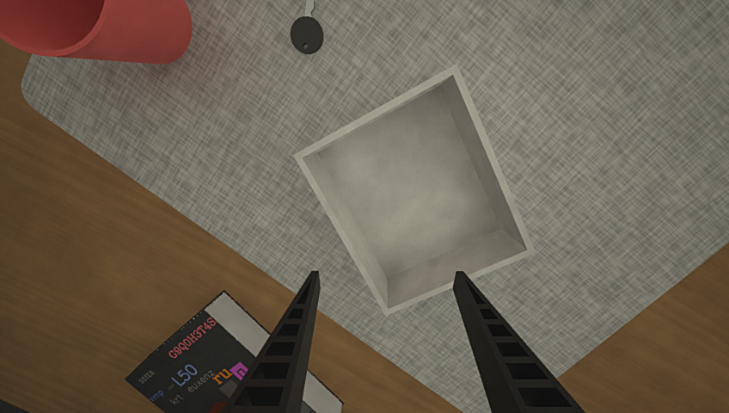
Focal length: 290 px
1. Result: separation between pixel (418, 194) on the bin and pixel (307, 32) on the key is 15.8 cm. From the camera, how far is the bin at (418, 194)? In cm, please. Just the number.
25.3
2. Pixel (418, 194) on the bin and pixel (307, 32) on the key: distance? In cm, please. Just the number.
15.8
